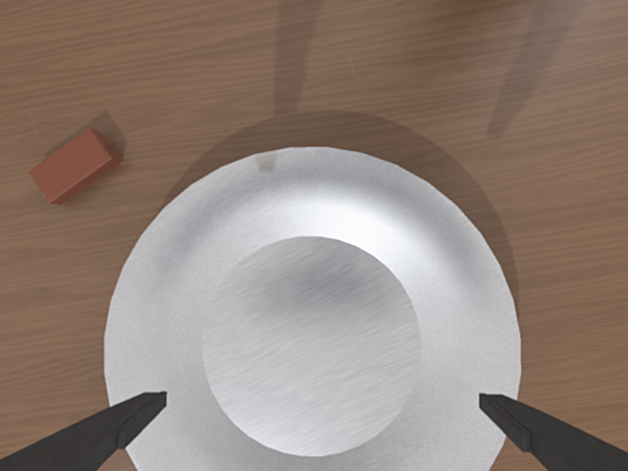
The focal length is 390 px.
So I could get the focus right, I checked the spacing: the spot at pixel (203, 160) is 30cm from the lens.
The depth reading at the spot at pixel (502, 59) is 29.6cm.
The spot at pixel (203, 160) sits 30cm from the camera.
